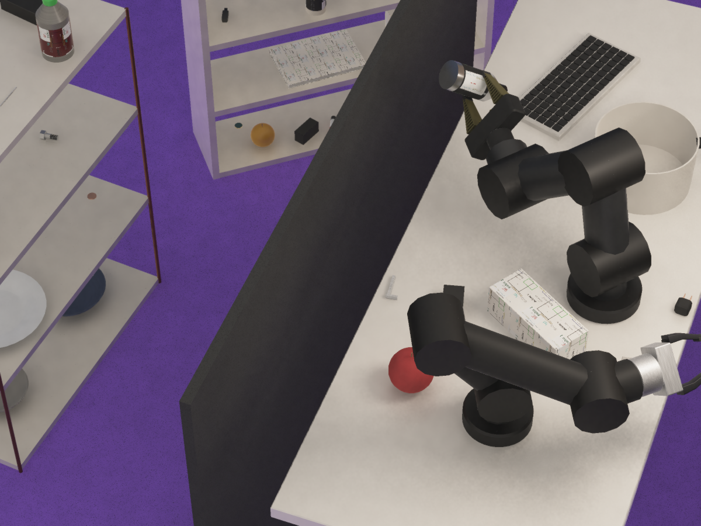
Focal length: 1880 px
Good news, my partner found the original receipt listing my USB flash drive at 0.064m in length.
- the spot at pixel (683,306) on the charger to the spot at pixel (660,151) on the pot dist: 0.43m
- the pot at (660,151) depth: 3.74m
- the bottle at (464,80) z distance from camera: 3.55m
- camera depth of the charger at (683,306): 3.44m
